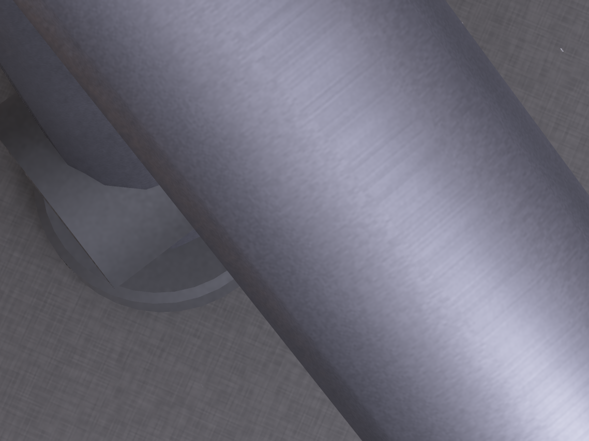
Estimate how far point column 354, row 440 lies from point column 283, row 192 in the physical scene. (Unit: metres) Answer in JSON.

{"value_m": 0.457}

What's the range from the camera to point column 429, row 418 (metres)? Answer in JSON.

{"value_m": 0.303}

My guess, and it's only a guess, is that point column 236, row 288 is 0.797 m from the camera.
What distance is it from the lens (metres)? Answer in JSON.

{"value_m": 0.749}

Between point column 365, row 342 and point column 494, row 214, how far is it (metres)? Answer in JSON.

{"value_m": 0.032}

